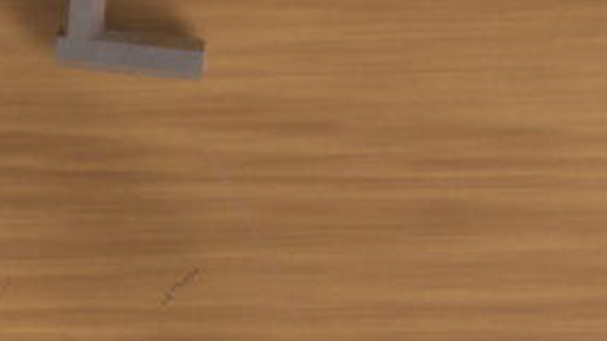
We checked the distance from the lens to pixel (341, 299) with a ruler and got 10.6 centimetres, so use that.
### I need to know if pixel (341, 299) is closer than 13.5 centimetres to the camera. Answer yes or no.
yes

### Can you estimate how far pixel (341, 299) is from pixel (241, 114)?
approx. 2 centimetres

